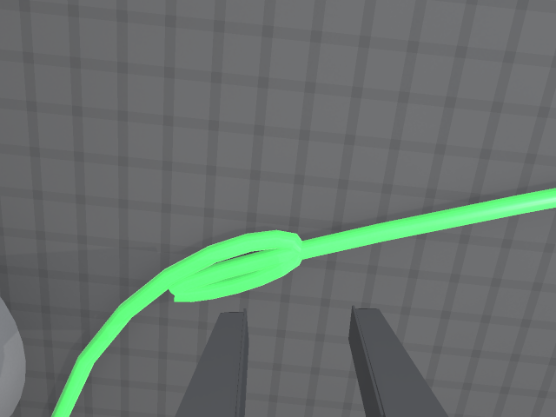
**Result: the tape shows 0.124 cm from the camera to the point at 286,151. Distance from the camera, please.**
I think there's been a mix-up: it looks like 0.124 meters, not 0.124 cm.

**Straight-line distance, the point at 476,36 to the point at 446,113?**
Straight line: 0.023 meters.

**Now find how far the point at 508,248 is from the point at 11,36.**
My estimate is 0.175 meters.

